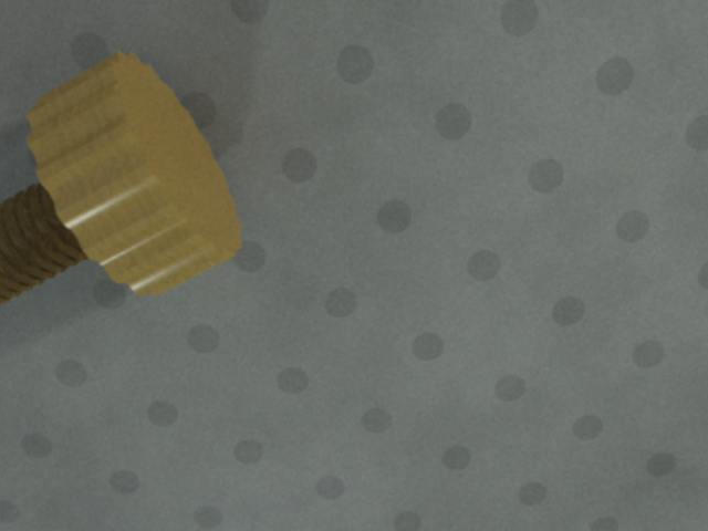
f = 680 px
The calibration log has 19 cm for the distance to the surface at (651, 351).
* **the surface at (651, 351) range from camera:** 19 cm
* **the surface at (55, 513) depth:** 20.2 cm
